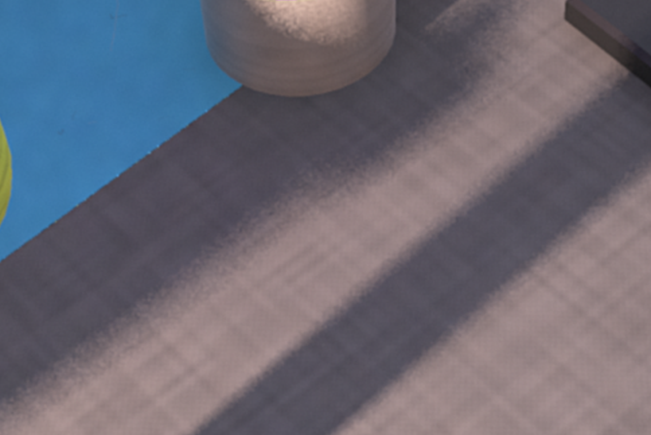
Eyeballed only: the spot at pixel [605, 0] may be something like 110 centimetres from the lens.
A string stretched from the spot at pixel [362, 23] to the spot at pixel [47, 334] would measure 13 centimetres.
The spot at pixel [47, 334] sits 46.7 centimetres from the camera.
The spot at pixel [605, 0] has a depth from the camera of 52.1 centimetres.
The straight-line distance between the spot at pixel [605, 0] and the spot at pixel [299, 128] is 10.2 centimetres.
